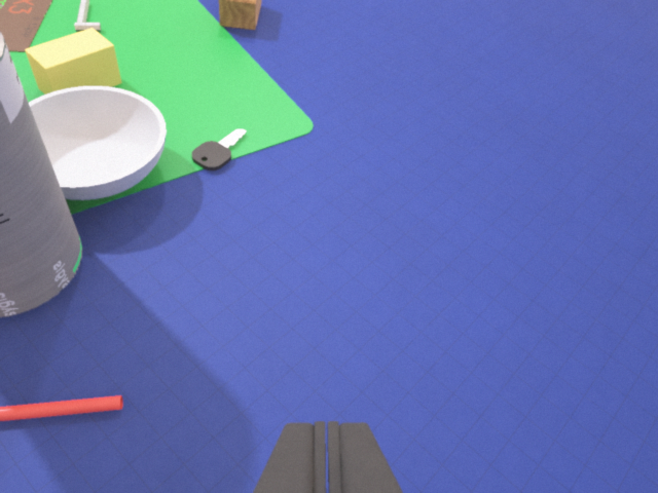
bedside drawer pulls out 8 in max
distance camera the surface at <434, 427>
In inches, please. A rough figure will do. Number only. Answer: 10
